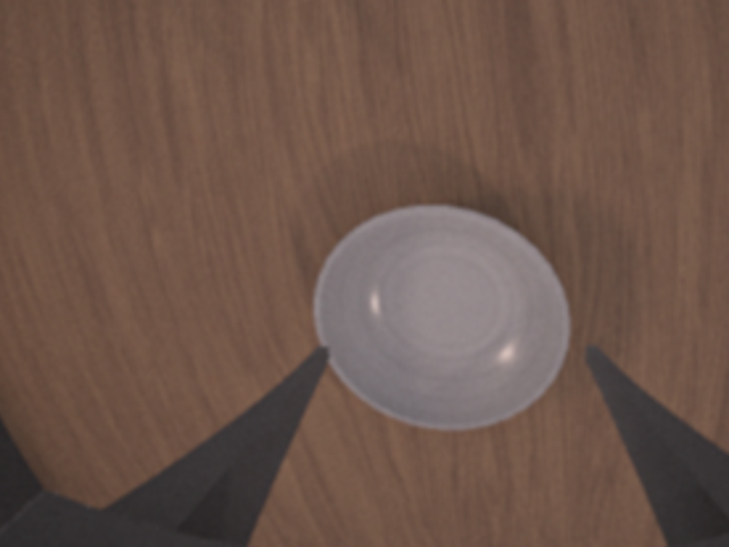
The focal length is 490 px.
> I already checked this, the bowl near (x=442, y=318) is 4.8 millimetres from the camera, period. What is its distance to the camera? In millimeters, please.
Roughly 306 millimetres. The 4.8 millimetres figure must have the wrong number or unit.
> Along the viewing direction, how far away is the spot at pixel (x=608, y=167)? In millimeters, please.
It's 242 millimetres away.
